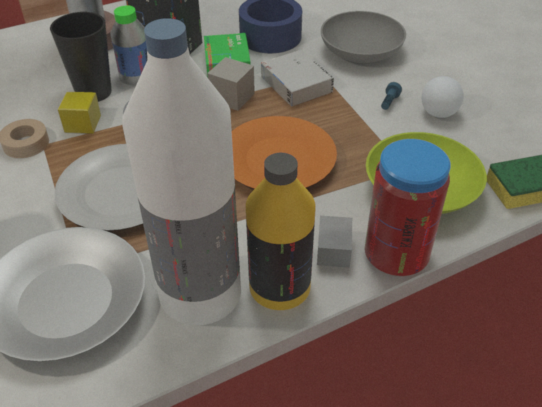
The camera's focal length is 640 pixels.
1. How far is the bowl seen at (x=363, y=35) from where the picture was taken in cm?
It's 104.7 cm away.
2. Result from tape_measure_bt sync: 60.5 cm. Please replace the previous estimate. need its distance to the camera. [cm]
60.5 cm.
